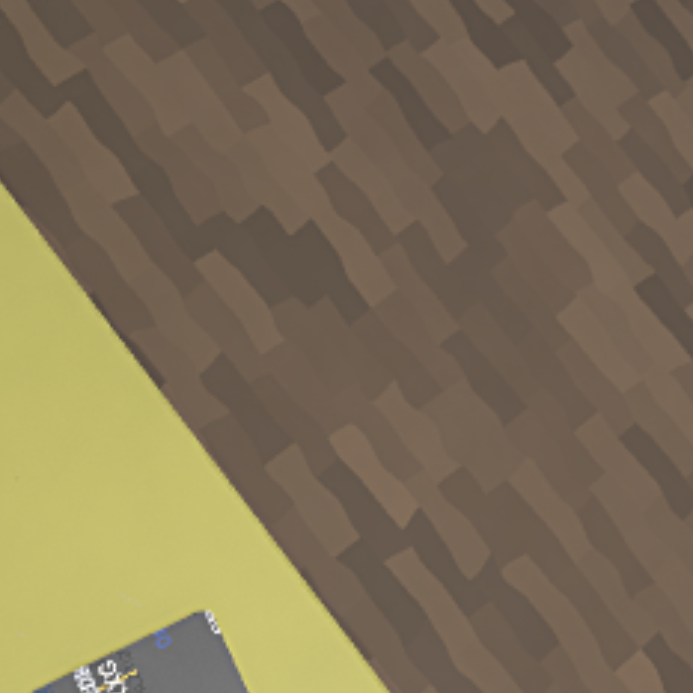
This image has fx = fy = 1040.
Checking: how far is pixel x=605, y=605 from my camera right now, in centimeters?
114.8

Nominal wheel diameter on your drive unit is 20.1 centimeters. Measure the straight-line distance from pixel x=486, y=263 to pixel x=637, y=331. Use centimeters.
19.7

